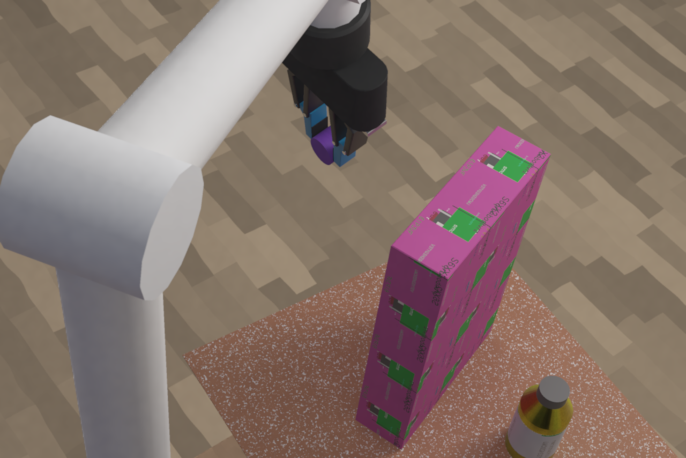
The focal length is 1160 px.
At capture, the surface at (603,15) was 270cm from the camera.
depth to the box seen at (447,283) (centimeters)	97
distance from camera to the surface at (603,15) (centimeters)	270
